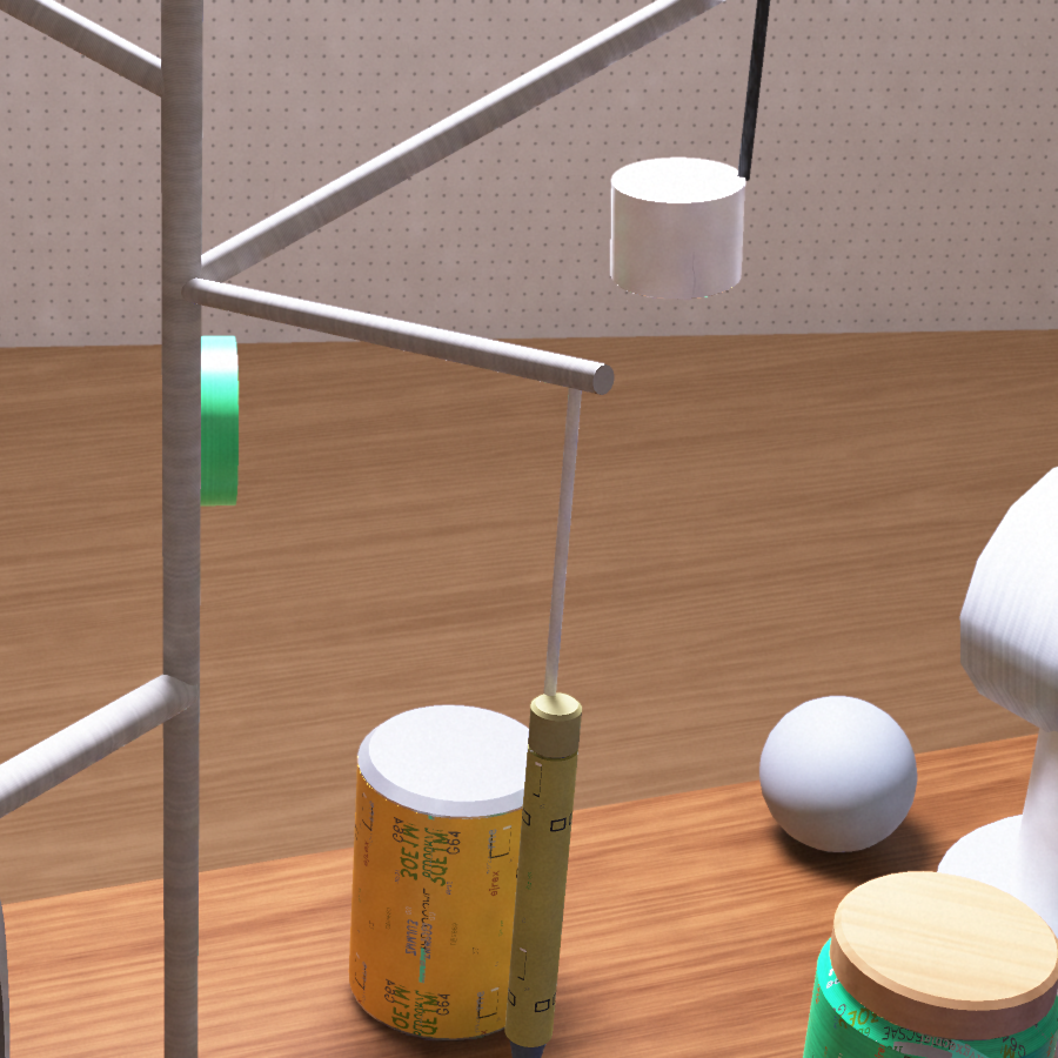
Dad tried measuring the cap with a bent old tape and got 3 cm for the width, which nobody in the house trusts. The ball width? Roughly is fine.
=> 7 cm
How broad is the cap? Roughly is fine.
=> 4 cm
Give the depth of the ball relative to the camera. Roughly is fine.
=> 99 cm
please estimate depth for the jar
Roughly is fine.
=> 72 cm
